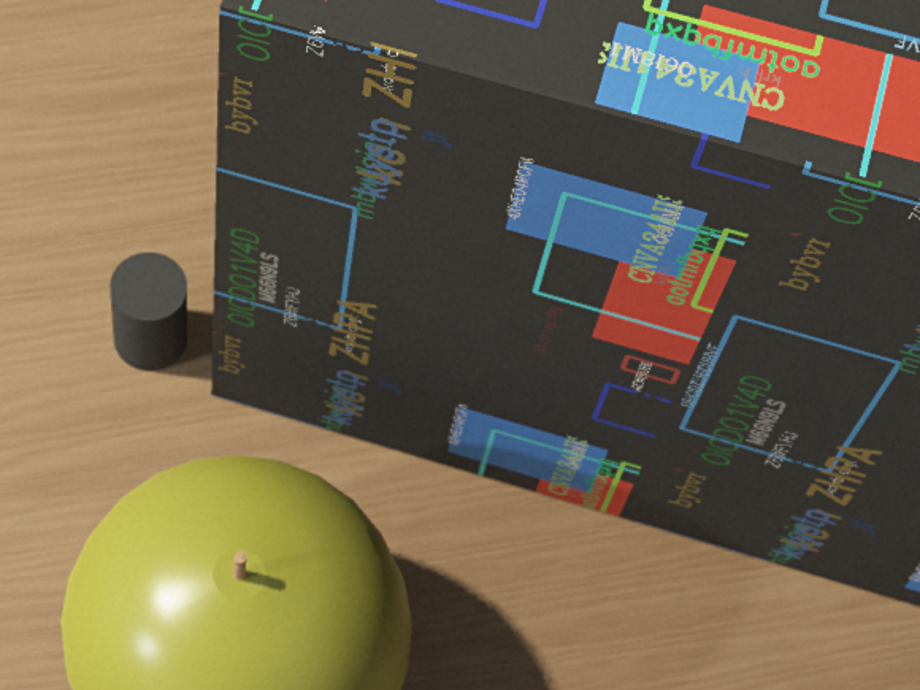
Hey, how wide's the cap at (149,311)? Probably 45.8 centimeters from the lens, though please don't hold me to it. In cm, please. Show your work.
Depth: about 54.7 cm
Endpoints: (111, 311), (186, 311)
Size in pixels = 186 - 111 = 75 px
Focal length: about 2260 px
True size = depth * size in pixels / focal length = 54.7 * 75 / 2260 = 1.8 cm
